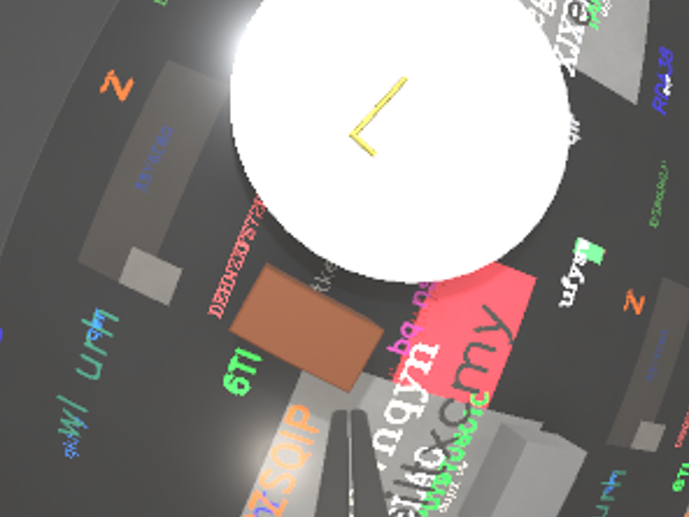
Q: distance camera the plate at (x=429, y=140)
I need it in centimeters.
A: Approx. 28.7 centimetres
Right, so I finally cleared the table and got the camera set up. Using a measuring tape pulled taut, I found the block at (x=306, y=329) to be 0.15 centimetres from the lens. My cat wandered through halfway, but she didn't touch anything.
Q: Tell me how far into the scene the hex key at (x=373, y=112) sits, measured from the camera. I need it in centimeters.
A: Approx. 27.8 centimetres
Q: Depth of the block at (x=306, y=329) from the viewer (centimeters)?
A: It looks closer to 23.7 centimetres, so I'd double-check that 0.15 centimetres.
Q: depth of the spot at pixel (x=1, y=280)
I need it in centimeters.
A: Approx. 25.6 centimetres
